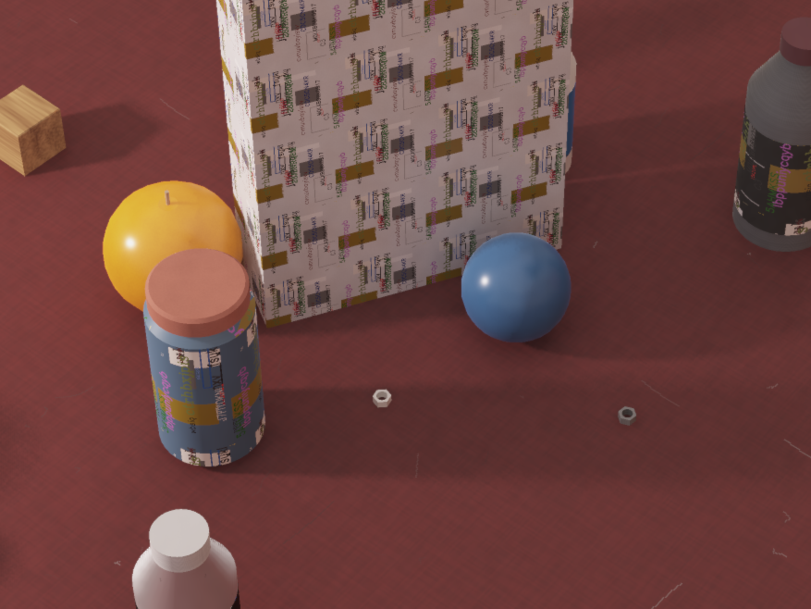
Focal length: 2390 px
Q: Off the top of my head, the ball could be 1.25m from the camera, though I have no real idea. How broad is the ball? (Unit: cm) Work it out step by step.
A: Distance ≈ 143.1 cm
Opposite edges: (461, 287), (571, 287)
Size in pixels = 571 - 461 = 110 px
Real size = distance * size in pixels / focal length = 143.1 * 110 / 2390 = 6.6 cm
